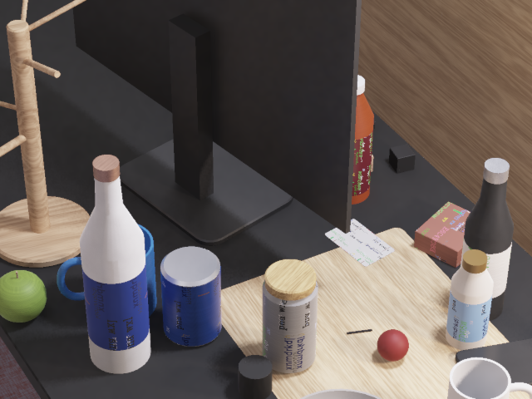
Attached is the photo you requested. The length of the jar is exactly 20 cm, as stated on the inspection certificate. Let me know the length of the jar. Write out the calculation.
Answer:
Actual size = 20.0 cm (your figure)
There's nothing to calculate: the length is 20.0 cm.
